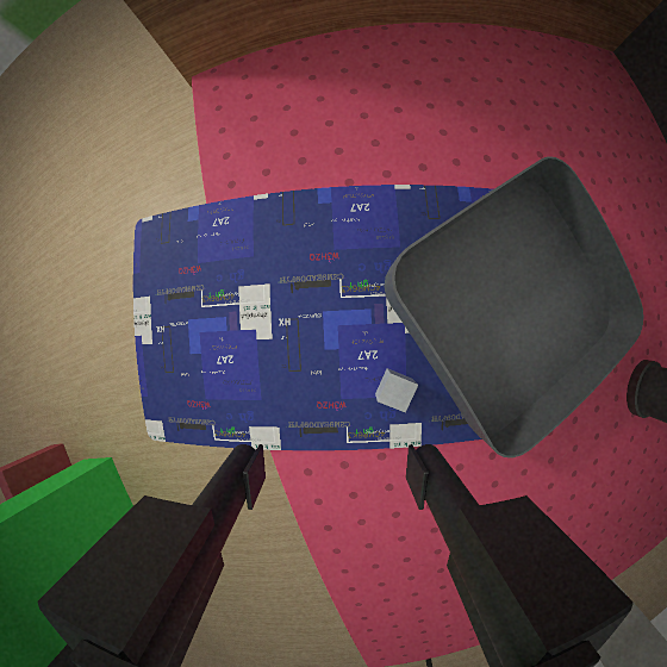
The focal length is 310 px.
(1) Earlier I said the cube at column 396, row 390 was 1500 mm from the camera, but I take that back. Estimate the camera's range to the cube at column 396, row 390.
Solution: 303 mm
